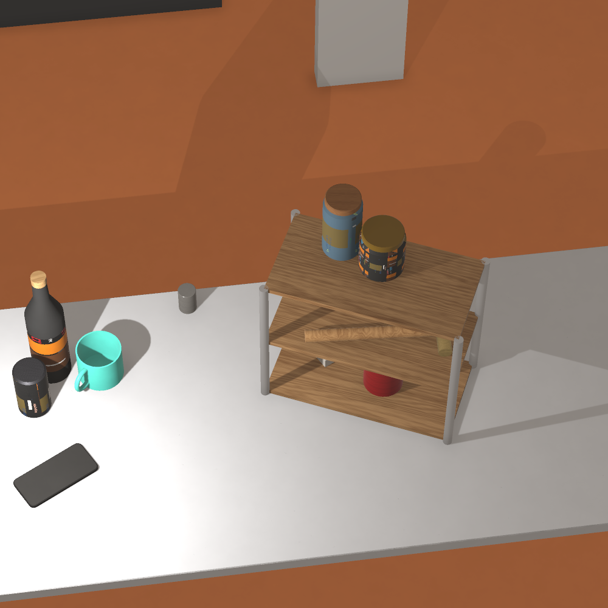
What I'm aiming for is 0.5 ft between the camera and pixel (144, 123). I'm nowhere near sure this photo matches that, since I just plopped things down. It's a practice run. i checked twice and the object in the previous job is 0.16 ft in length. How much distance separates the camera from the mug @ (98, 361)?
13.8 ft
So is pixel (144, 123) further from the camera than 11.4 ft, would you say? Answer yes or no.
yes
